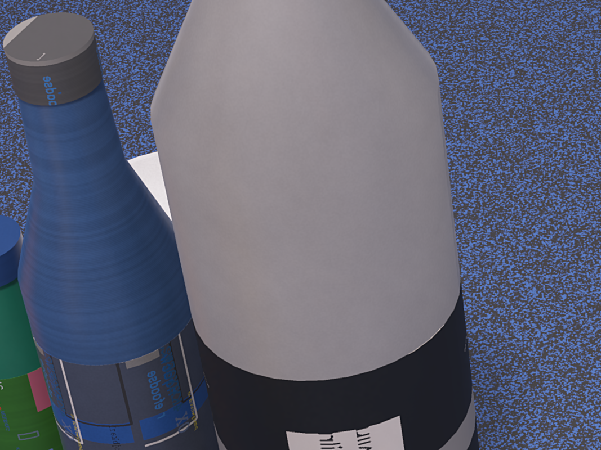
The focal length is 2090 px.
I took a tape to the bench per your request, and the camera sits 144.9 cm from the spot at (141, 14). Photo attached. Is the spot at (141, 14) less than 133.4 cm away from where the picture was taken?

no

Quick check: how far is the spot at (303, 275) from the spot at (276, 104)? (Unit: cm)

7 cm

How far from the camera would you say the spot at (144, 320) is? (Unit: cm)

91 cm

